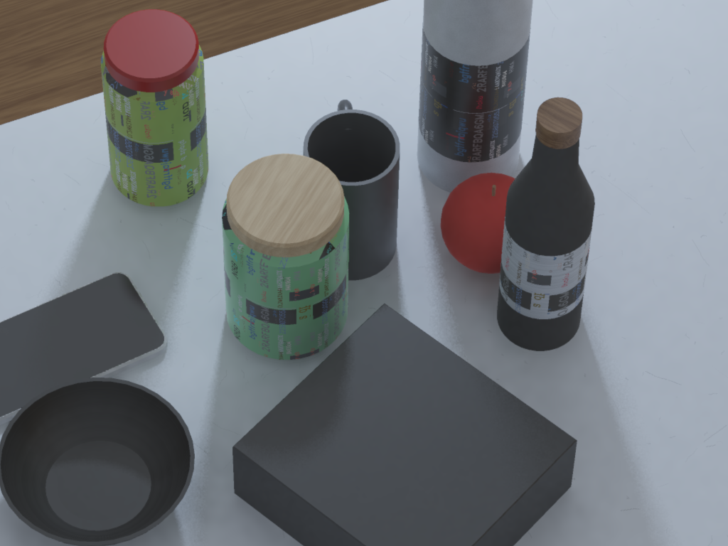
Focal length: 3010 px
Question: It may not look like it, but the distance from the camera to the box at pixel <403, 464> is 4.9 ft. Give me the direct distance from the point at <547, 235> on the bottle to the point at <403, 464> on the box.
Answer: Straight line: 0.4 ft.

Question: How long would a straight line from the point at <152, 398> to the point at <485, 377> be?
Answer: It comes to 0.6 ft.

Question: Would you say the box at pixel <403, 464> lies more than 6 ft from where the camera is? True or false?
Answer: false

